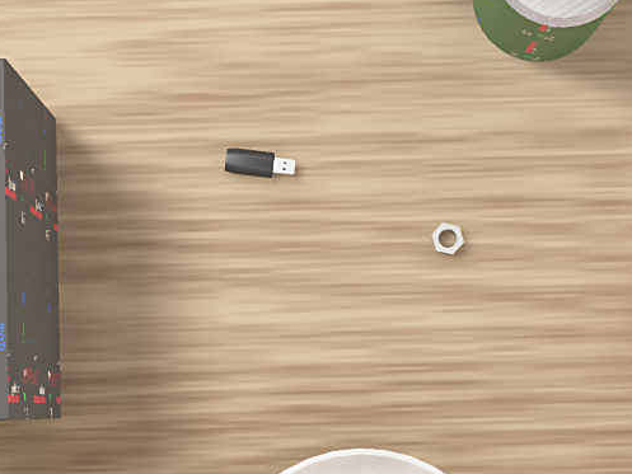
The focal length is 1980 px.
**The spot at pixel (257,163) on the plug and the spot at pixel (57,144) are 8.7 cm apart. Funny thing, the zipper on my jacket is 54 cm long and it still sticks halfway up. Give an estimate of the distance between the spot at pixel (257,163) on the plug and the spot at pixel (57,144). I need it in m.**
Between the spot at pixel (257,163) on the plug and the spot at pixel (57,144), the distance is 0.087 metres.

